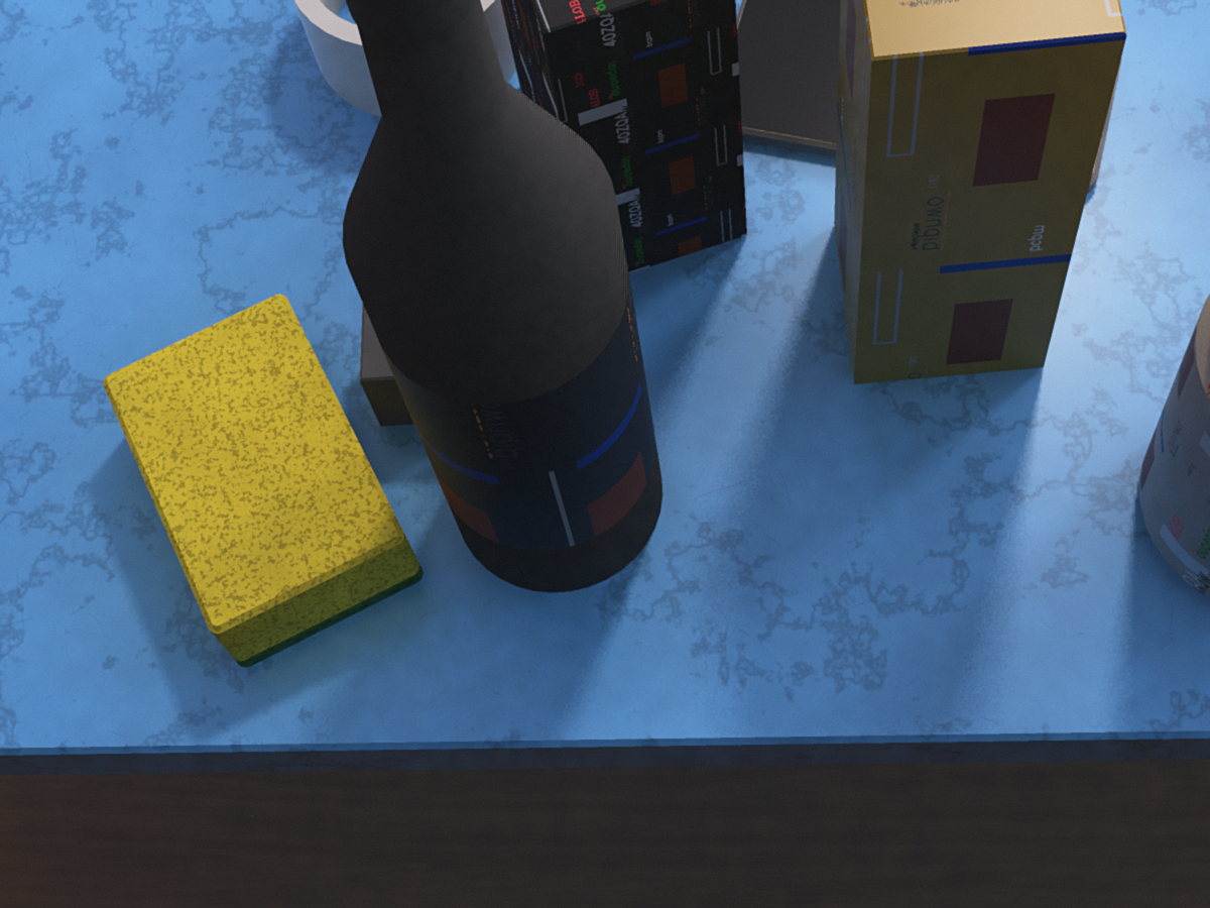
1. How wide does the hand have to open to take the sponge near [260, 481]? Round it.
I'd put it at 7 centimeters.
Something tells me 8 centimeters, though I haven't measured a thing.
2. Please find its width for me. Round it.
Just about 7 centimeters.
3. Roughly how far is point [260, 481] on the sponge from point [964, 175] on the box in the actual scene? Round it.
Roughly 26 centimeters in a straight line.
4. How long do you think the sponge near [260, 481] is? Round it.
12 centimeters or so.
